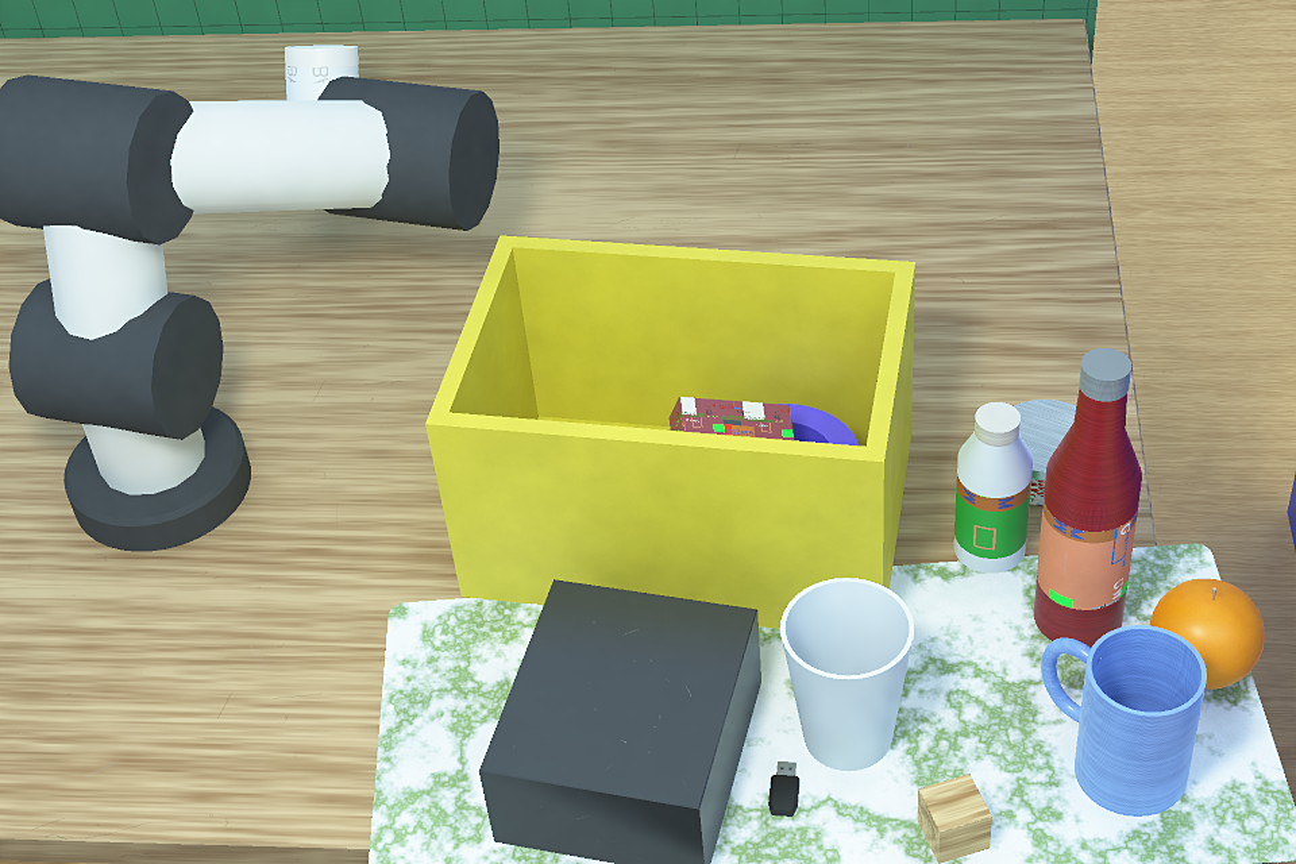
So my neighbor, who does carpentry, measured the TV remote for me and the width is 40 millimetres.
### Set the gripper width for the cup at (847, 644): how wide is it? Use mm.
The cup at (847, 644): about 73 millimetres.

